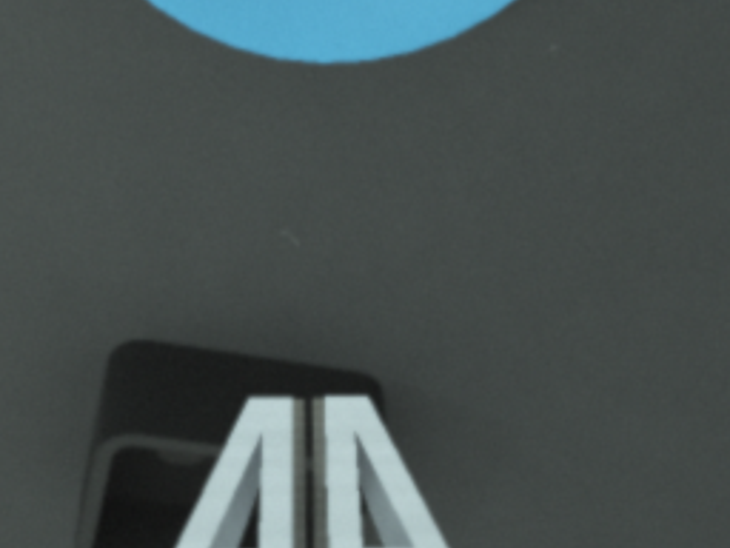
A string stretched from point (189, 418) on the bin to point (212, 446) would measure 0.018 meters.
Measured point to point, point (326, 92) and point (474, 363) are 0.182 meters apart.
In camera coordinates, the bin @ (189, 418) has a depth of 0.585 meters.
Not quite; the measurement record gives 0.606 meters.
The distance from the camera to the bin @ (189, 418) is 0.606 meters.
